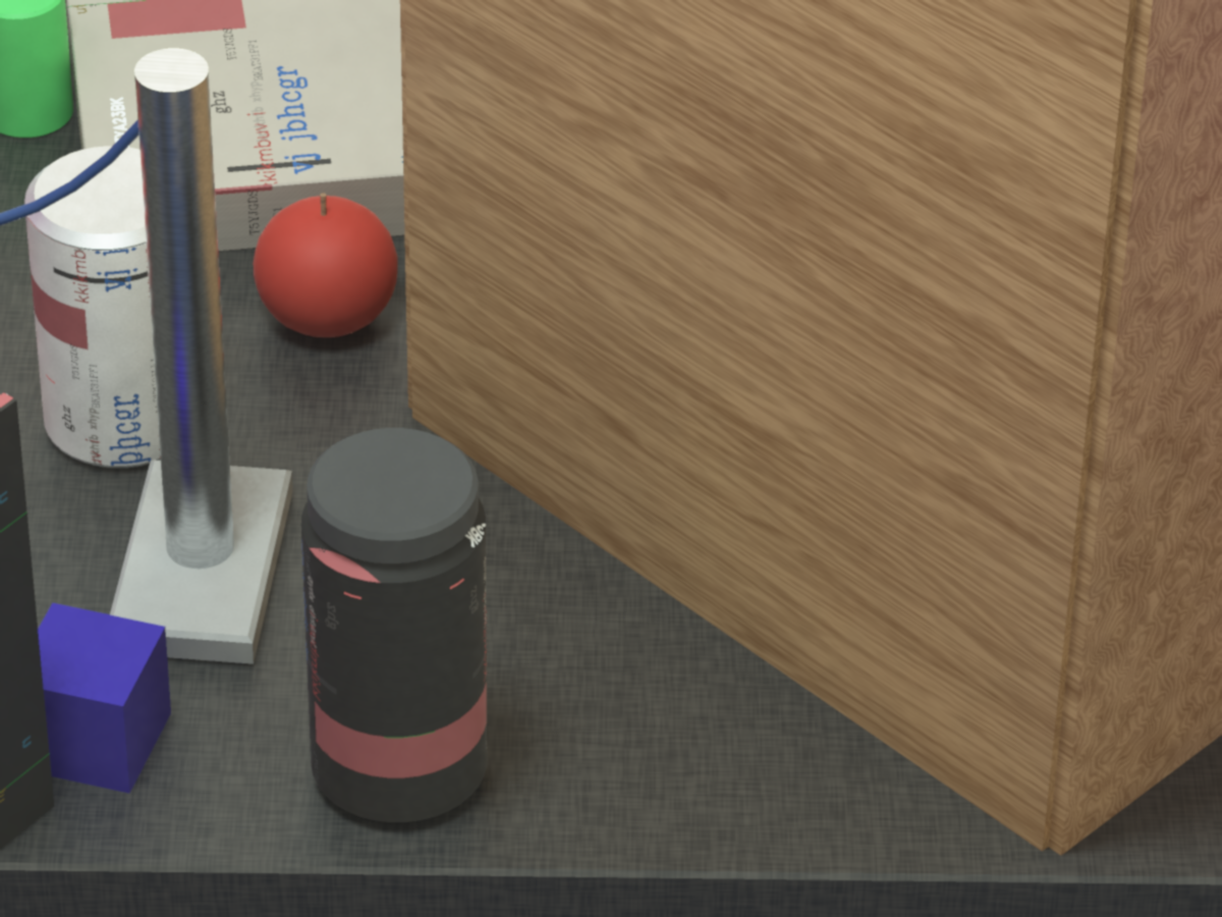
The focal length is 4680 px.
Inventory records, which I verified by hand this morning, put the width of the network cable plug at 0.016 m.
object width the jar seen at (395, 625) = 0.07 m
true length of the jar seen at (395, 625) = 0.15 m
